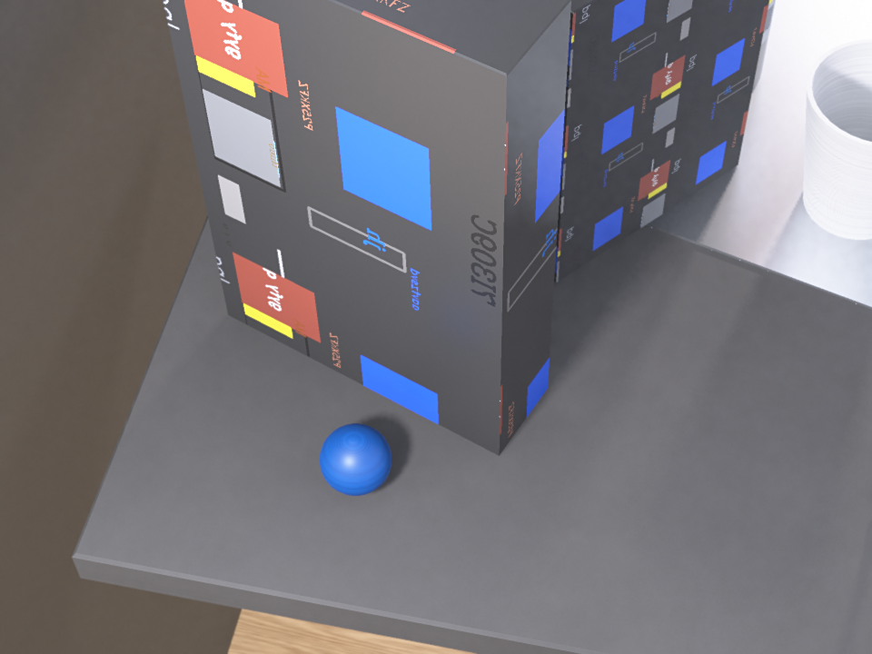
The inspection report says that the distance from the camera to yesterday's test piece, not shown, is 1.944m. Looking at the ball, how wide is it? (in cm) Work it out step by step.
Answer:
Distance from the camera ≈ 87.4 cm
Edges: (320, 459), (391, 459)
Size in pixels = 391 - 320 = 71 px
Focal length ≈ 1610 px
Real size = distance from the camera · size in pixels / focal length = 87.4 · 71 / 1610 = 3.9 cm
